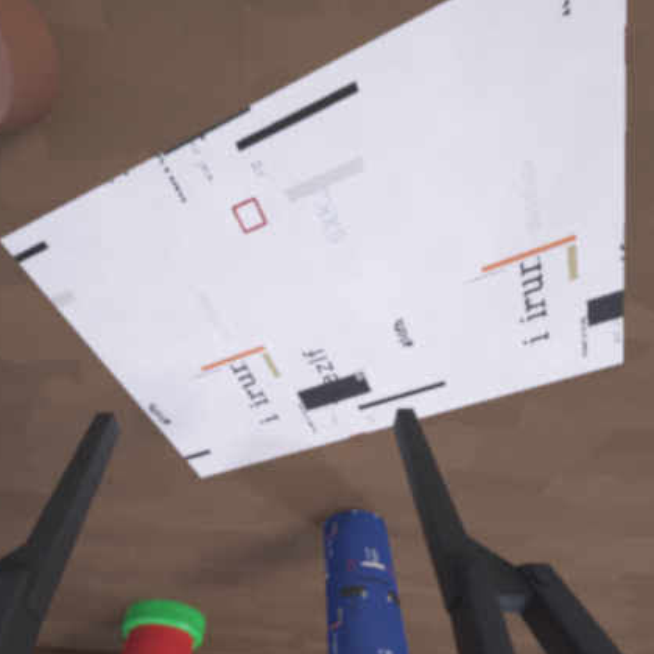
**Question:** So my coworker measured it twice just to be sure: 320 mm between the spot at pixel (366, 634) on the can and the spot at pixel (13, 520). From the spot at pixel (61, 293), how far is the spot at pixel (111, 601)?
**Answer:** about 386 mm

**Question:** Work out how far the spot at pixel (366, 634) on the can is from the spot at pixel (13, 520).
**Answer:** 320 mm

